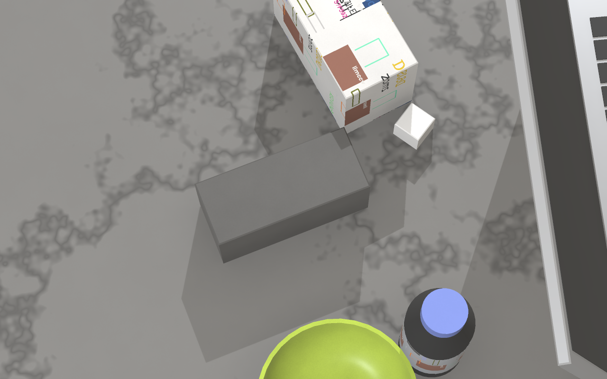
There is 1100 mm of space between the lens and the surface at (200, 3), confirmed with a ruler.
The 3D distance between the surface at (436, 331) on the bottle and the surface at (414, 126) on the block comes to 202 mm.
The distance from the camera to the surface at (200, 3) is 1100 mm.
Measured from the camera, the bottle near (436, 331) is 899 mm away.
